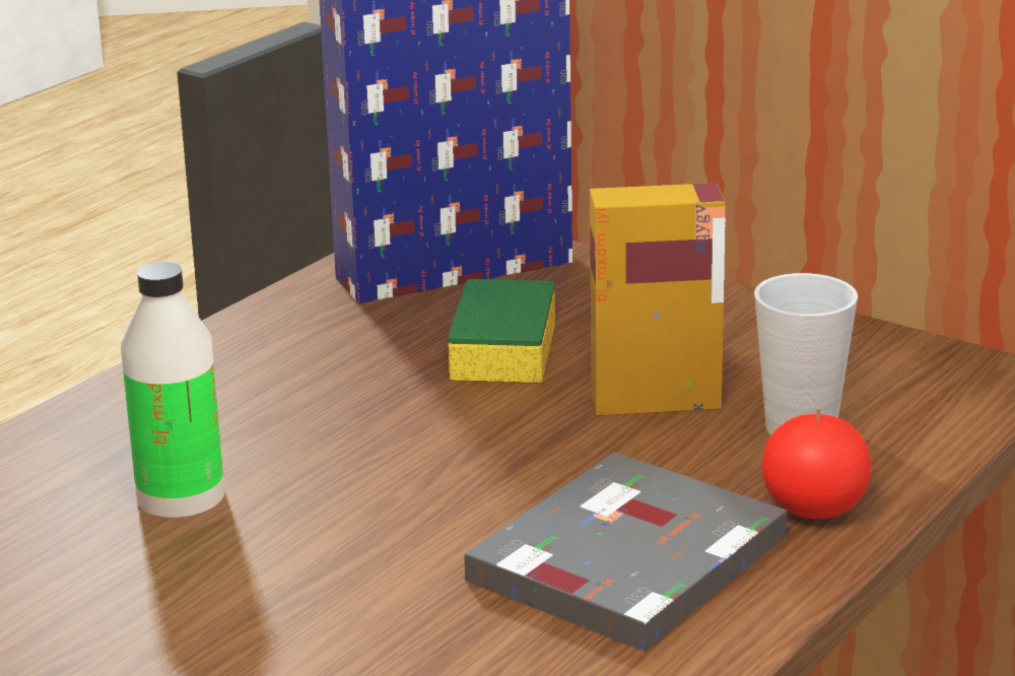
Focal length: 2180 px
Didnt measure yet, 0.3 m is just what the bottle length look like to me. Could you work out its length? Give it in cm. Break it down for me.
Depth ≈ 149.2 cm
Edge pixels: (158, 262), (181, 515)
Span in pixels = √((181 − 158)² + (515 − 262)²) = 254 px
Physical span = depth × span in pixels / focal length = 149.2 × 254 / 2180 = 17.4 cm
